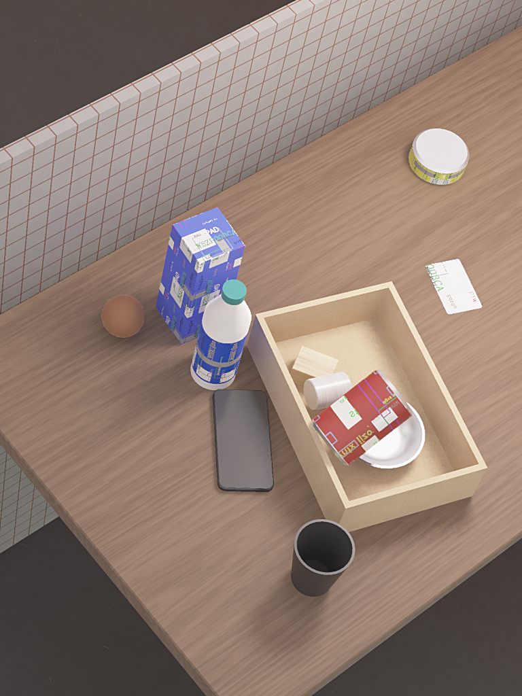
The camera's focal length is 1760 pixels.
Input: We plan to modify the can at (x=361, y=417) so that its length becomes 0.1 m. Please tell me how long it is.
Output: 0.11 m
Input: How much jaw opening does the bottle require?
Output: 0.06 m
